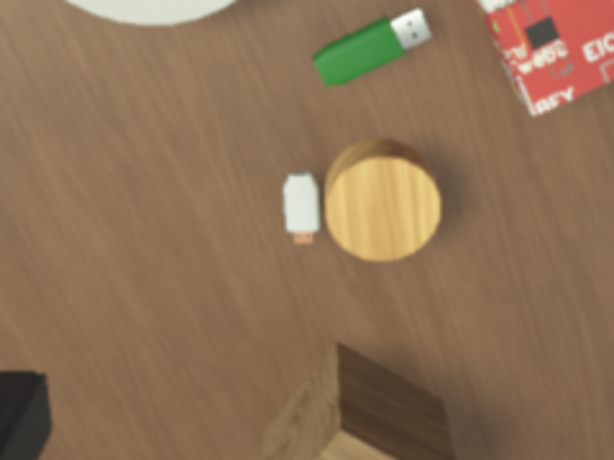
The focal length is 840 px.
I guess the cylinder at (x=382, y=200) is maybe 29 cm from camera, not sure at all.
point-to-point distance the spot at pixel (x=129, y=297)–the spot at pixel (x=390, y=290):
12 cm
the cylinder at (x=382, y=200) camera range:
33 cm
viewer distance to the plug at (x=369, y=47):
31 cm
